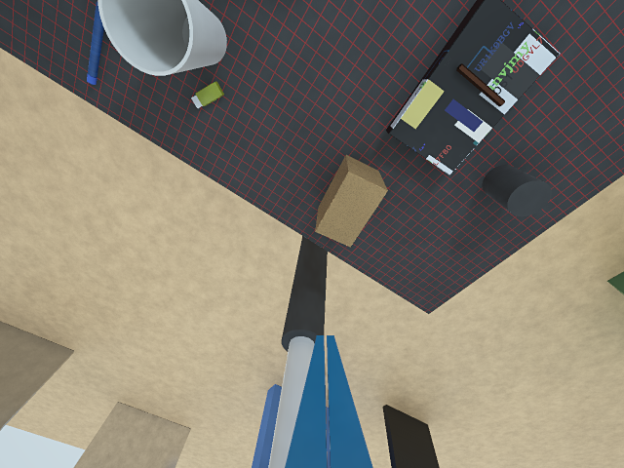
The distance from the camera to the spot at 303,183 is 40 centimeters.
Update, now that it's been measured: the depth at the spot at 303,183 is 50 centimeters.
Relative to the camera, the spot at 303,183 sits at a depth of 50 centimeters.
